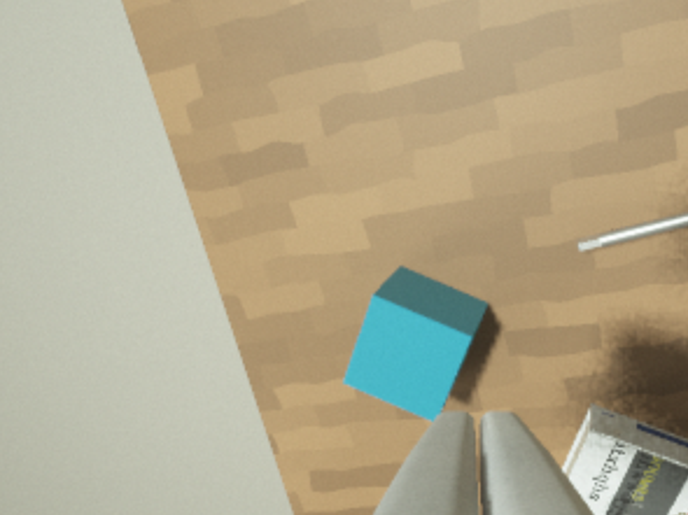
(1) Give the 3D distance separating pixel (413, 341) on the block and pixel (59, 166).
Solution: The distance is about 121.4 centimeters.
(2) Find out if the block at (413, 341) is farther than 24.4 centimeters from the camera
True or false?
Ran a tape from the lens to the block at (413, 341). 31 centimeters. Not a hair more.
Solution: true
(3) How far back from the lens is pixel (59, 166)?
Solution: It's 140.4 centimeters away.
